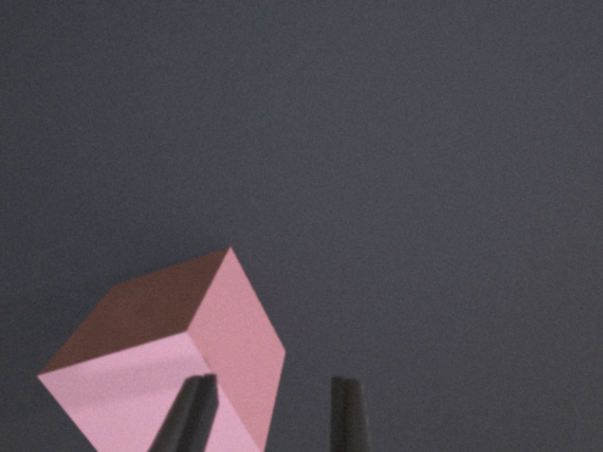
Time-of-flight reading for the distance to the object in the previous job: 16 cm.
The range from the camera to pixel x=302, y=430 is 17 cm.
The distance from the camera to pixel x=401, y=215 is 14 cm.
